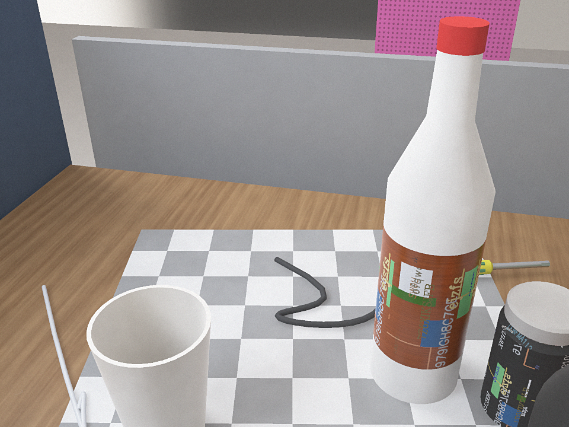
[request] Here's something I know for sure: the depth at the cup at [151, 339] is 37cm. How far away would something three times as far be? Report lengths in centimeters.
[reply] It works out to 111cm.
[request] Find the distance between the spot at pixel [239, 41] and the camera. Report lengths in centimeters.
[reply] The camera is 376.6cm from the spot at pixel [239, 41].
